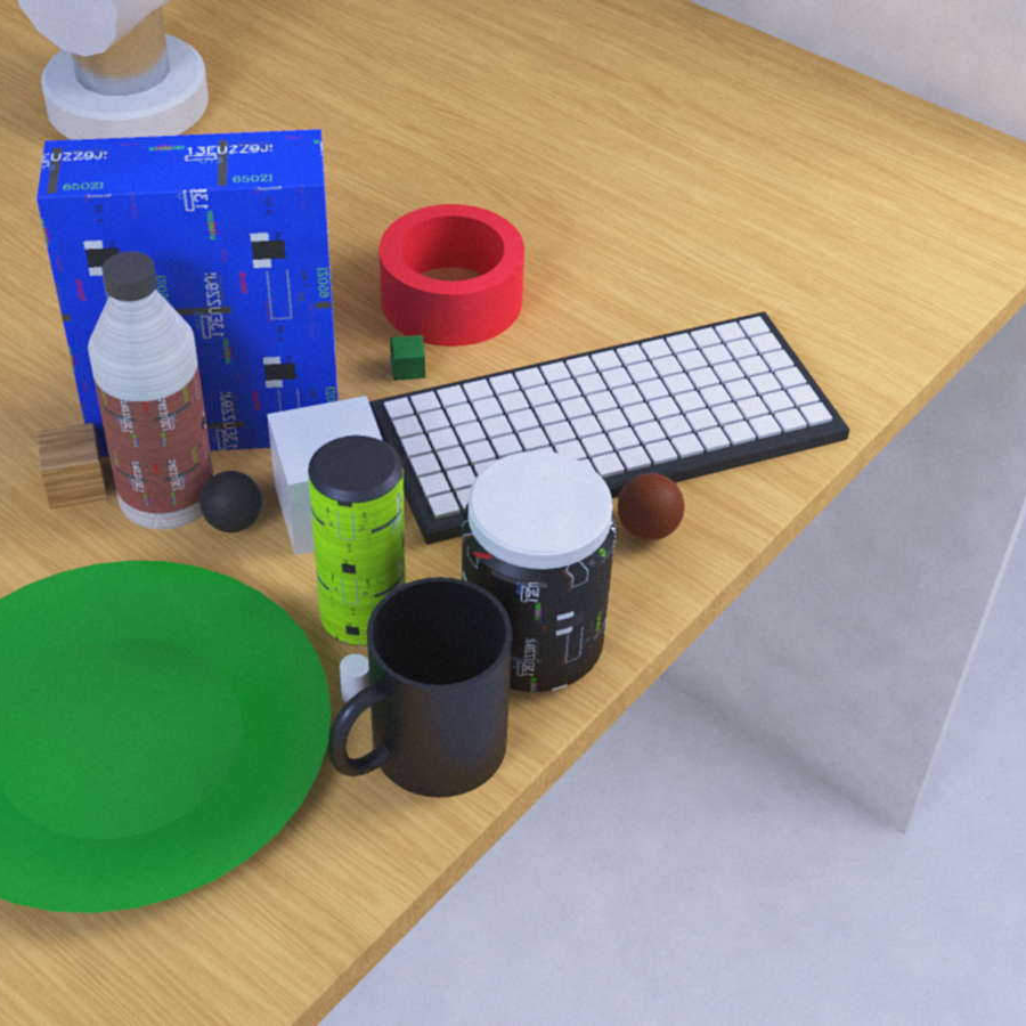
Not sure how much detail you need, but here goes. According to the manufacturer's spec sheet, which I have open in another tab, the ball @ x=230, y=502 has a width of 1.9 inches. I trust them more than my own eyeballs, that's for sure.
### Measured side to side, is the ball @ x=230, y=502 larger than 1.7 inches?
Yes.

